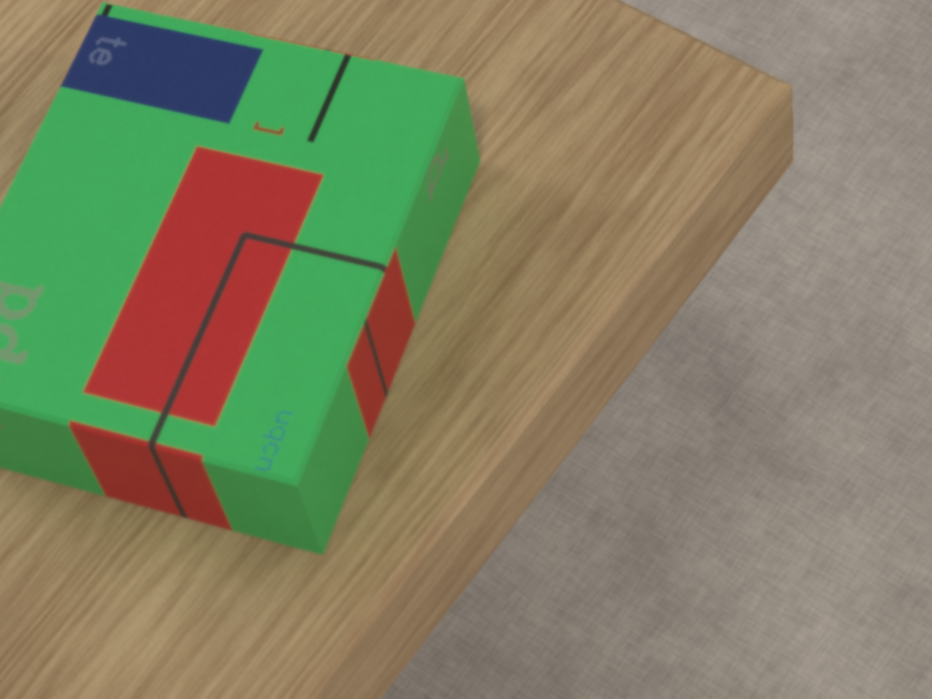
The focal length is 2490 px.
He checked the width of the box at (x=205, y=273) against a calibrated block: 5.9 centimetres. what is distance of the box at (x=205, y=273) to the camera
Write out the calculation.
Actual span ≈ 5.9 cm, as given
Endpoints: (9, 187), (406, 345)
Apparent span = √((406 - 9)² + (345 - 187)²) = 427 px
Distance from the camera = focal length · actual span / apparent span = 2490 · 5.9 / 427 = 34.4 cm
